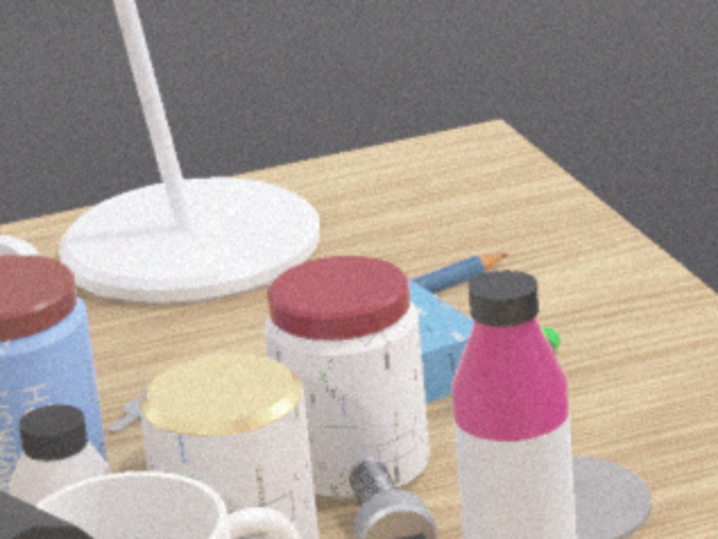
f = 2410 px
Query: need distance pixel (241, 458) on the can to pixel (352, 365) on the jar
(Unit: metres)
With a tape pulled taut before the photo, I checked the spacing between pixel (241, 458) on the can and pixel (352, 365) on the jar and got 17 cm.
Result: 0.17 m
